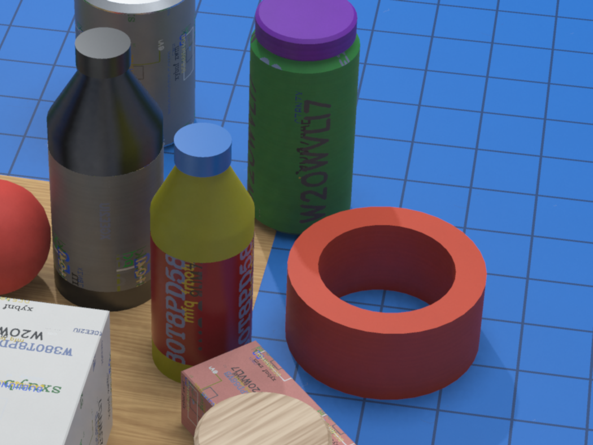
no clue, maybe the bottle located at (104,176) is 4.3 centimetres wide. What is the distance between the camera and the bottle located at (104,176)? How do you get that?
Real size ≈ 6.3 cm
Edge pixels: (49, 172), (163, 167)
Size in the image = √((163 - 49)² + (172 - 167)²) = 114 px
Focal length ≈ 2220 px
Distance = focal length · real size / size in the image = 2220 · 6.3 / 114 = 122.7 cm
